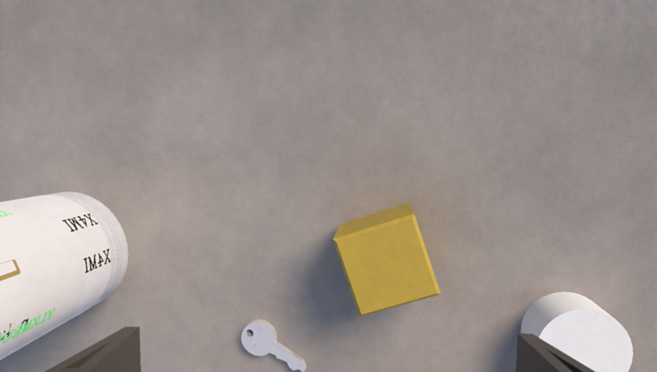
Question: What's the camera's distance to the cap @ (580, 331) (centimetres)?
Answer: ~19 cm

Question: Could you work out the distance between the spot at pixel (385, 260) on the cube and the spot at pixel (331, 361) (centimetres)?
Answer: ~7.9 cm

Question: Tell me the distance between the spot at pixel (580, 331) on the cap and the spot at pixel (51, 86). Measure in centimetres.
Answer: ~28.5 cm

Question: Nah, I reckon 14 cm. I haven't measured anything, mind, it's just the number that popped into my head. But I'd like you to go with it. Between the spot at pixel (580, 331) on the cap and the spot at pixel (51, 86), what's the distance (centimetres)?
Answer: ~28.5 cm

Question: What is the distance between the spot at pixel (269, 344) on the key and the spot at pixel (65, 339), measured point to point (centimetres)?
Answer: ~12 cm

